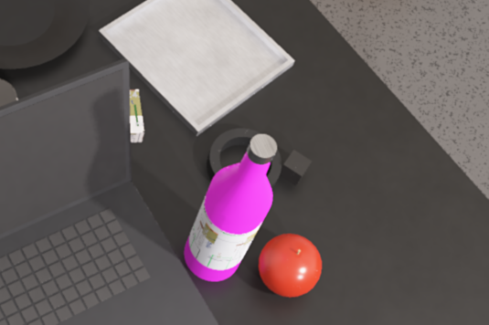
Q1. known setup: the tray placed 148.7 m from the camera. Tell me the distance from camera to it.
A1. About 148.7 centimeters, going by the photo. Is 148.7 m a typo?

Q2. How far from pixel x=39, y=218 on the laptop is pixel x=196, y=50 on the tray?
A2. 37.3 centimeters

